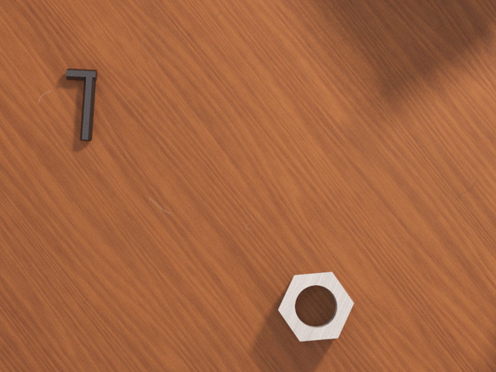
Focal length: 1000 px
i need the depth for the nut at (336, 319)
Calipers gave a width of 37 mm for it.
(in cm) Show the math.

Real size = 3.7 cm (from the question)
Edge pixels: (286, 293), (346, 320)
Apparent size = √((346 − 286)² + (320 − 293)²) = 66 px
Distance = focal length × real size ÷ apparent size = 1000 × 3.7 ÷ 66 = 56.1 cm
